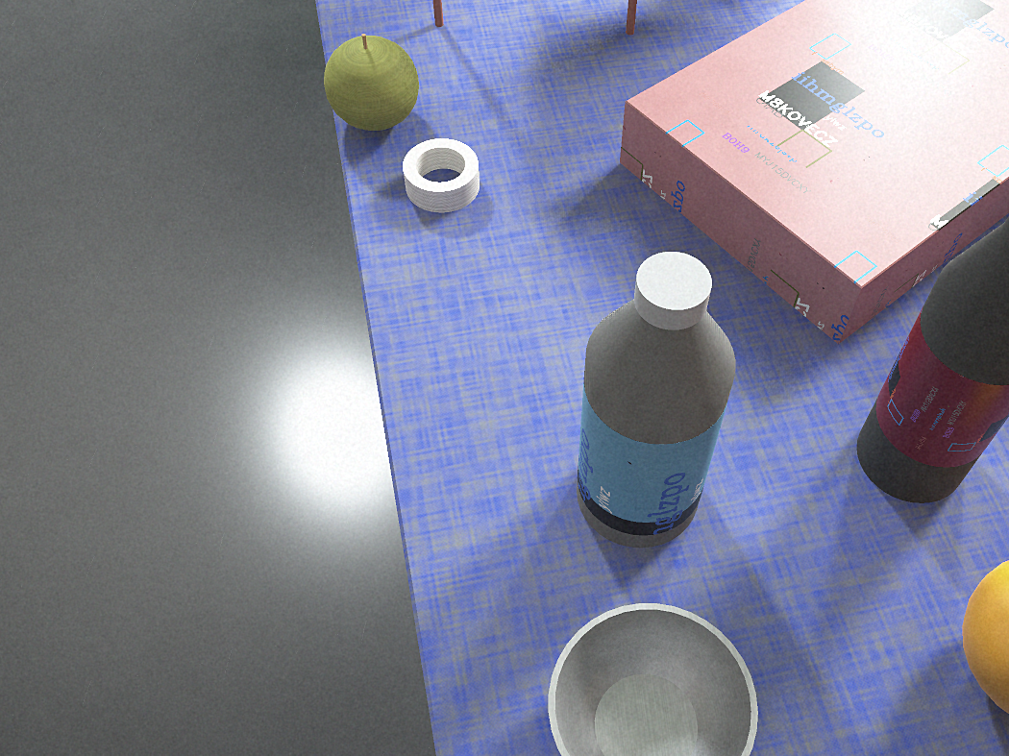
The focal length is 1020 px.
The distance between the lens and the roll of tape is 676 mm.
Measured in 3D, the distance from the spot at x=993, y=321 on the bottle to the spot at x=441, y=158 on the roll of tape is 381 mm.
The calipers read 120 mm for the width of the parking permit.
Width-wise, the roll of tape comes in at 48 mm.
